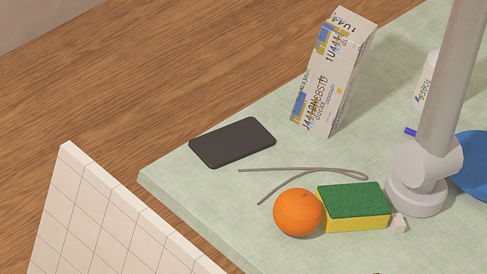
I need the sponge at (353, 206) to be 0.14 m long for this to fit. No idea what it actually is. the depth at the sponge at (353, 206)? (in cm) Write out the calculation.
Actual size ~ 11.3 cm
Opposite edges: (321, 209), (388, 204)
Size in the image = sqrt((388 - 321)**2 + (209 - 204)**2) = 67 px
Focal length ~ 2520 px
Depth = focal length * actual size / size in the image = 2520 * 11.3 / 67 = 425.0 cm
